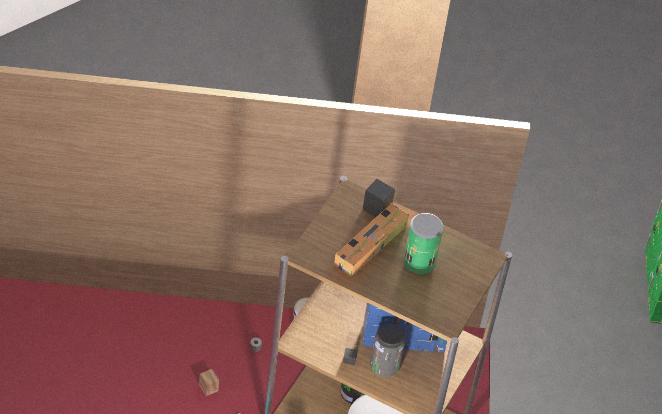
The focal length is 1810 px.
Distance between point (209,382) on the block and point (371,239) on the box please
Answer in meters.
~0.68 meters

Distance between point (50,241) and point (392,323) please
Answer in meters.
~1.1 meters

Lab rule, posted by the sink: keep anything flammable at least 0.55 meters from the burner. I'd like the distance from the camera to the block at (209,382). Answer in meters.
~4.13 meters

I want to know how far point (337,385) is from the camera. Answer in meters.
~4.2 meters

